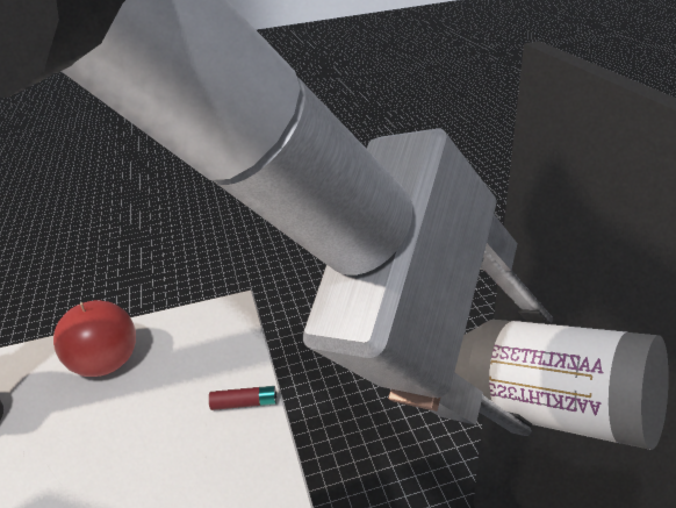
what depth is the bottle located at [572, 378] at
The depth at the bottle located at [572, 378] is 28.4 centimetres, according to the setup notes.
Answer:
The camera depth at the bottle located at [572, 378] is 28.4 centimetres.
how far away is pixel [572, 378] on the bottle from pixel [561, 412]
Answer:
Pixel [572, 378] on the bottle and pixel [561, 412] are 1.9 centimetres apart.
